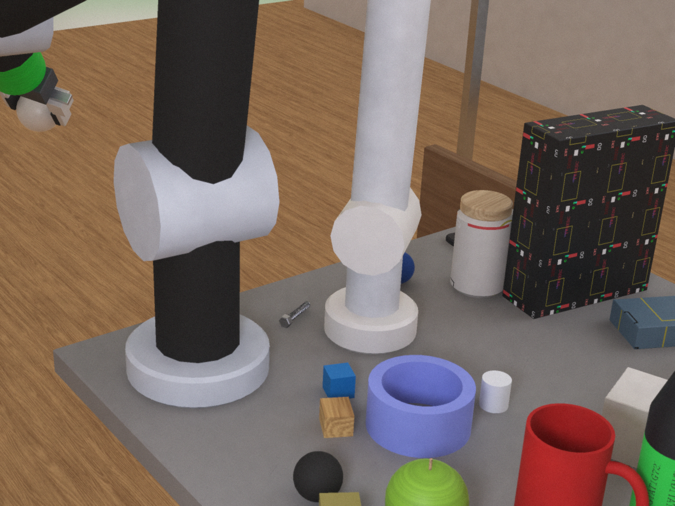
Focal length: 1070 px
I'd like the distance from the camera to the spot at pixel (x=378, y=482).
Approx. 37 inches.
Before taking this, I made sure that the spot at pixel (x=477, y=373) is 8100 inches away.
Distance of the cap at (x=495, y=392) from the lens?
Approx. 40.6 inches.
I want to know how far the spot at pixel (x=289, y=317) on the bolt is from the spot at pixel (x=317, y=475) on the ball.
Approx. 12.1 inches.
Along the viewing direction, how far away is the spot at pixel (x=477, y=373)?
I think there's been a mix-up: it looks like 43.6 inches, not 8100 inches.
